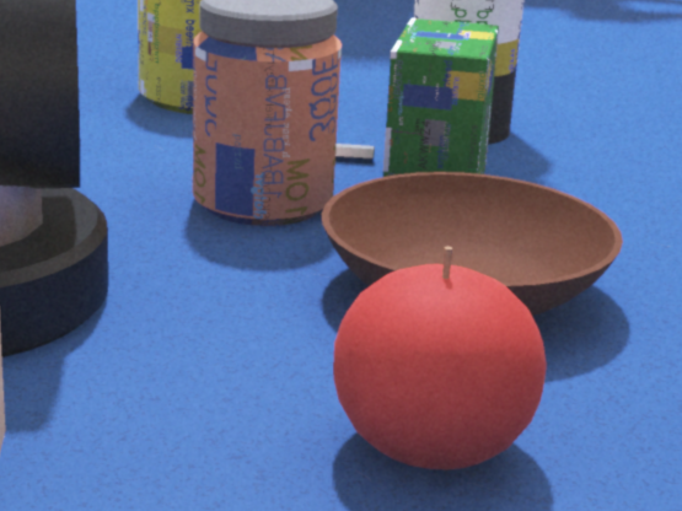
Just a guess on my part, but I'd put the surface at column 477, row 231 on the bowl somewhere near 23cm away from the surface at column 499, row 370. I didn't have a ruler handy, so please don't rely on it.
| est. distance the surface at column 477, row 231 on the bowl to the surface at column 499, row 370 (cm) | 19.9 |
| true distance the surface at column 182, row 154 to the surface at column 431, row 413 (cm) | 34.2 |
